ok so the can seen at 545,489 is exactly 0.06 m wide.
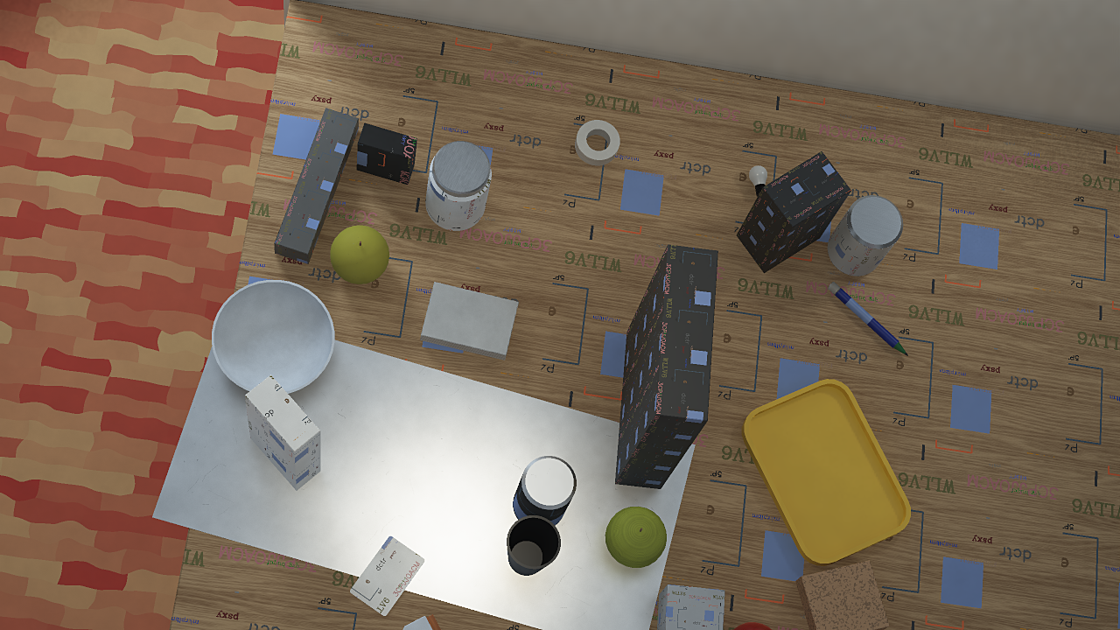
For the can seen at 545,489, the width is 0.06 m.
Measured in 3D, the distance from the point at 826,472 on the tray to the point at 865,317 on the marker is 0.2 m.
